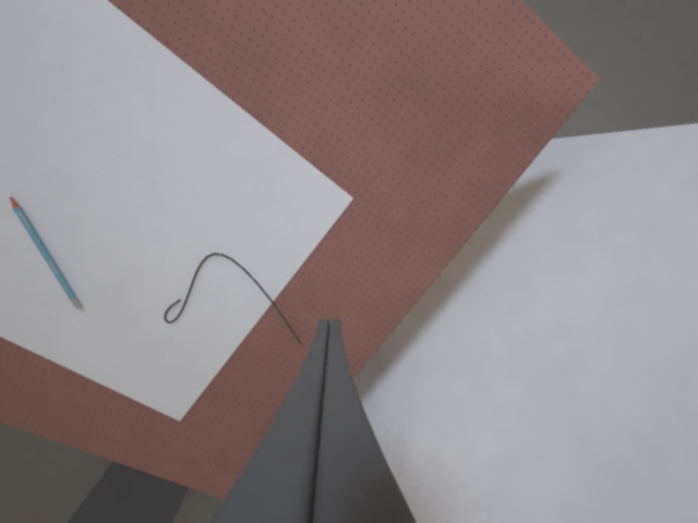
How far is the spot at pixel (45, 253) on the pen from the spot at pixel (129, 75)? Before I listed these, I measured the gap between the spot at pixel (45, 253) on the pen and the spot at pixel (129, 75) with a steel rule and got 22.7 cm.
22.7 cm, as you mentioned.
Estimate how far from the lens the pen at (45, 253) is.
Depth: 32 cm.
